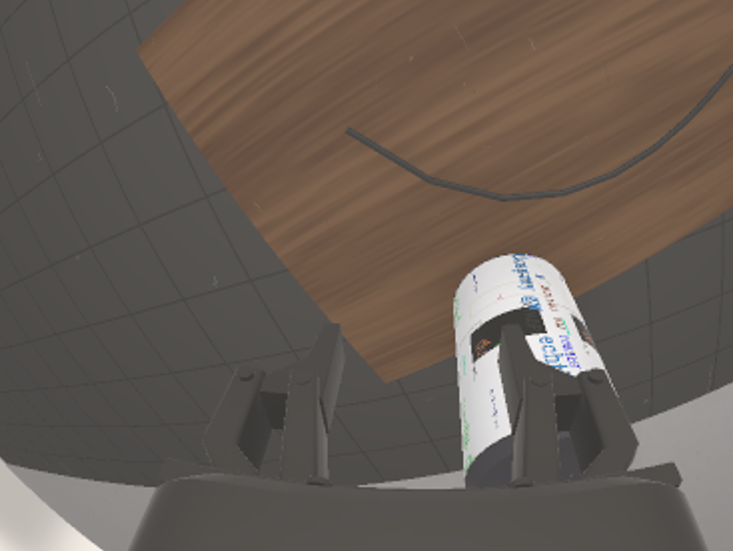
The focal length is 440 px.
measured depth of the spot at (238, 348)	293 mm
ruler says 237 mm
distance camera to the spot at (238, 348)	237 mm
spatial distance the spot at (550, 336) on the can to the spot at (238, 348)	167 mm
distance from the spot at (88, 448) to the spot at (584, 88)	475 mm
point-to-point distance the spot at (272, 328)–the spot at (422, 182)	109 mm
